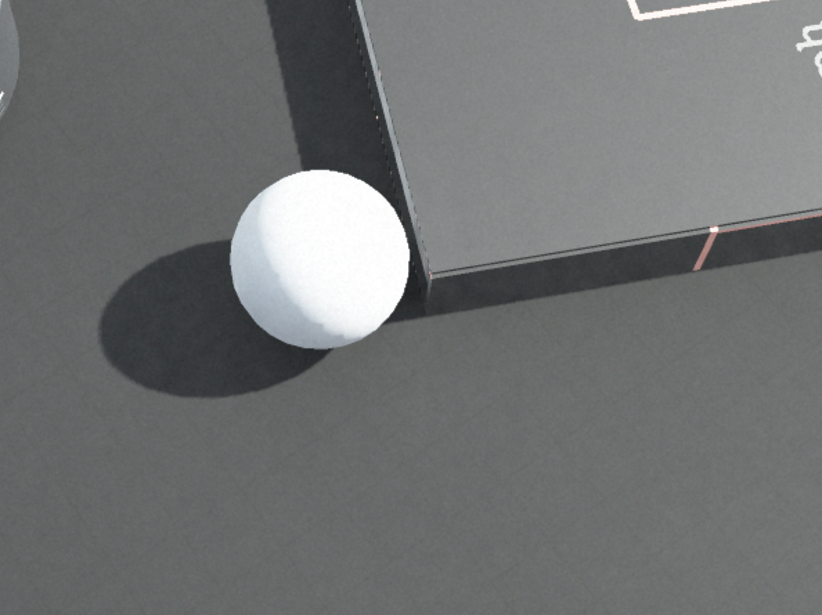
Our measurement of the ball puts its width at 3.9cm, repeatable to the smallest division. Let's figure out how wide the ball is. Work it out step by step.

Physical size = 3.9 cm (from the question)
So the width is 3.9 cm.
